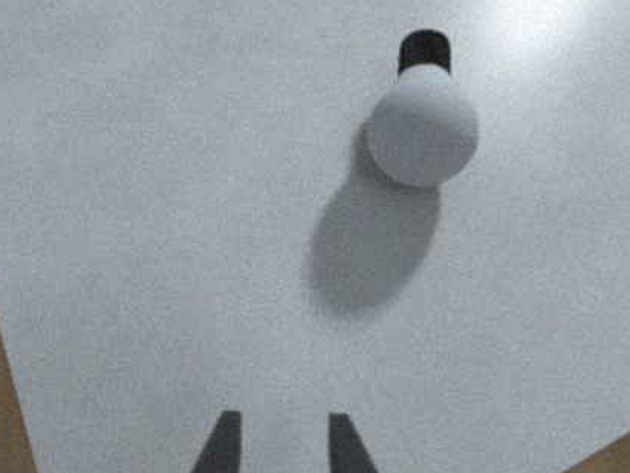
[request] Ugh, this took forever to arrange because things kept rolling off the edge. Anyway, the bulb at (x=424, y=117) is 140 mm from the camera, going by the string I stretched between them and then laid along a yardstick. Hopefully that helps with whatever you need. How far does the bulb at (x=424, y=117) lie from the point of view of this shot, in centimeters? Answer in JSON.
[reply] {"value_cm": 14}
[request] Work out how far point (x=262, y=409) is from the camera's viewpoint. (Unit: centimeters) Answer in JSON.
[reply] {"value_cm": 13.1}
